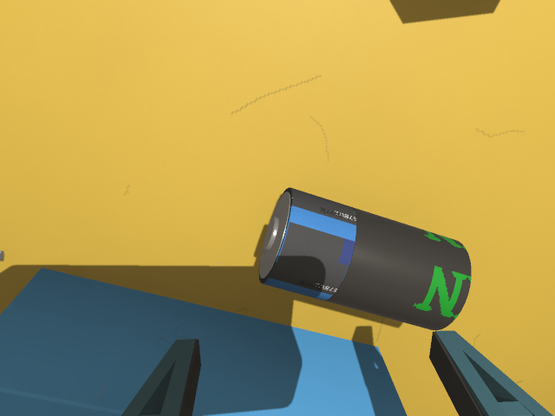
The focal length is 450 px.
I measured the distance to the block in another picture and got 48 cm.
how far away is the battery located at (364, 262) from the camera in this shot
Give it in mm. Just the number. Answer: 108
